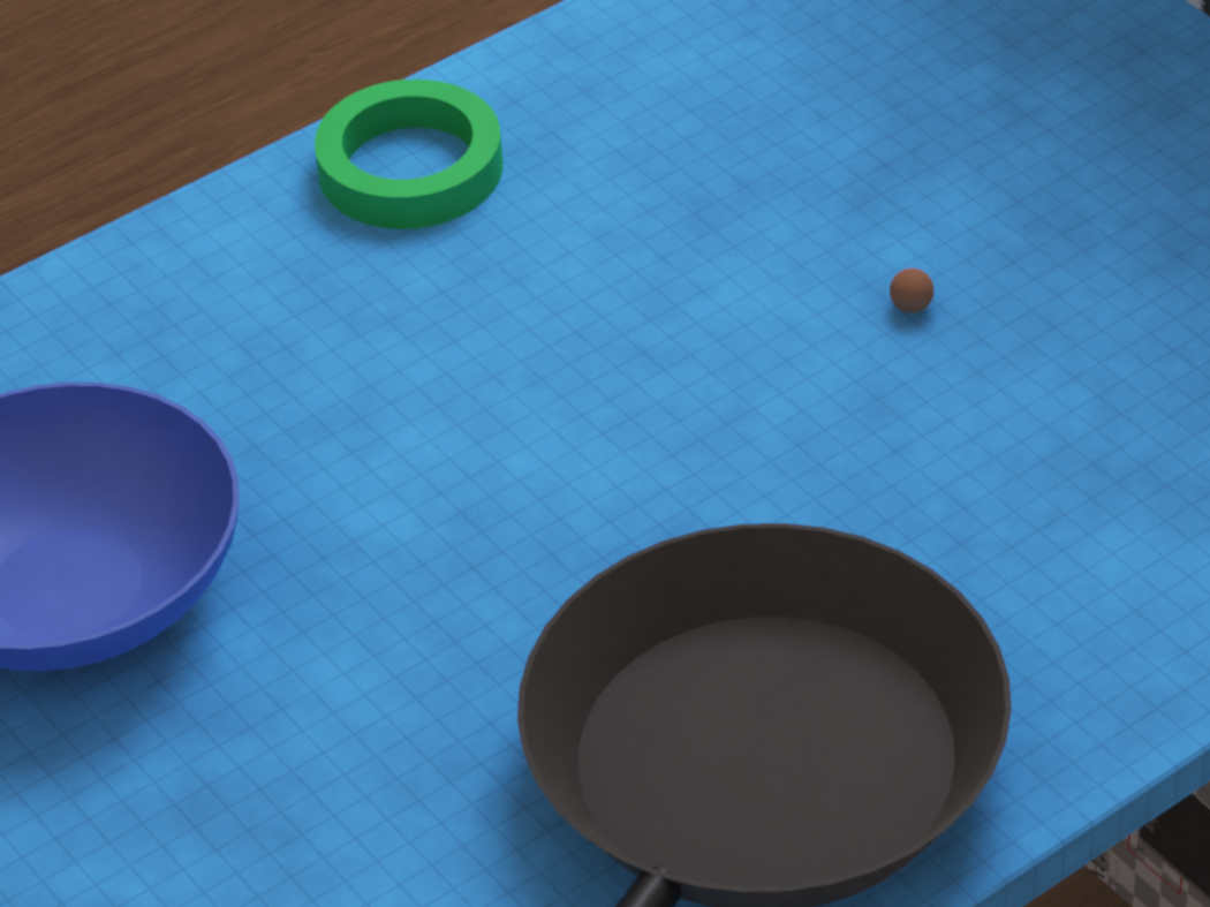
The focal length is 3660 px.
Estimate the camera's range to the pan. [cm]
about 183 centimeters
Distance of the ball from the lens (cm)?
about 203 centimeters
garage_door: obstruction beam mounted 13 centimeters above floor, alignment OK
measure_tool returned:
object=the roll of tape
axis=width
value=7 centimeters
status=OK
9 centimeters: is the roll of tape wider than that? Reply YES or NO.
NO
